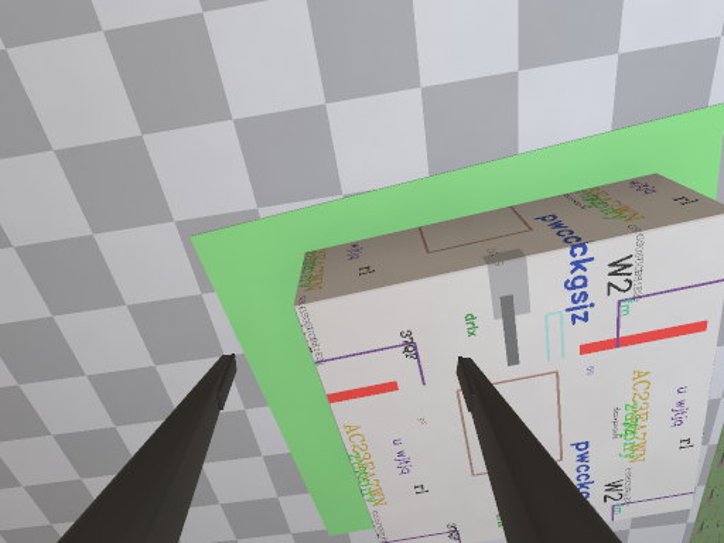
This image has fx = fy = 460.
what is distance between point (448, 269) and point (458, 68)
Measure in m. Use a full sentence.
The direct distance between point (448, 269) and point (458, 68) works out to 0.105 meters.
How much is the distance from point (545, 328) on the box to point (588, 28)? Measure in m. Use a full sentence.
The segment joining point (545, 328) on the box and point (588, 28) has a length of 0.152 meters.
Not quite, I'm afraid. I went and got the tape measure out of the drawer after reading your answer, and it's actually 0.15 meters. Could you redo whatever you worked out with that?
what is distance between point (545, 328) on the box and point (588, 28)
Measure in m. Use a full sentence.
Point (545, 328) on the box and point (588, 28) are 0.15 meters apart.
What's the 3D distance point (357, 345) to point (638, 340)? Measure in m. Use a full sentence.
Going straight from point (357, 345) to point (638, 340) covers 0.145 meters.
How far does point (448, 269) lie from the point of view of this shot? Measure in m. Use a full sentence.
Point (448, 269) has a depth from the camera of 0.218 meters.
